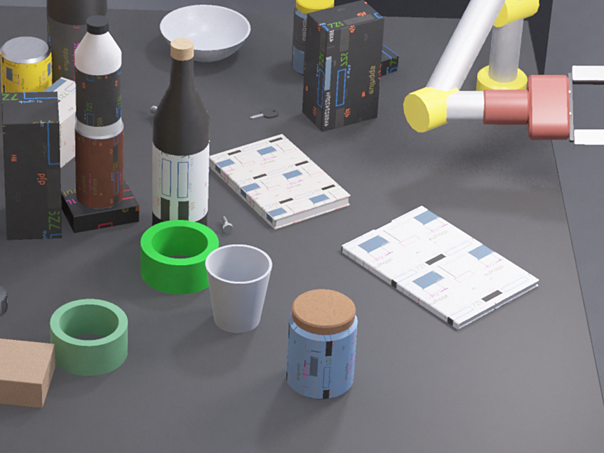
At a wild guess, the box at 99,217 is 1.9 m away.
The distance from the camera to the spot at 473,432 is 2.84 m.
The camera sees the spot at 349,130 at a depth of 3.4 m.
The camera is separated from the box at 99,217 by 3.15 m.
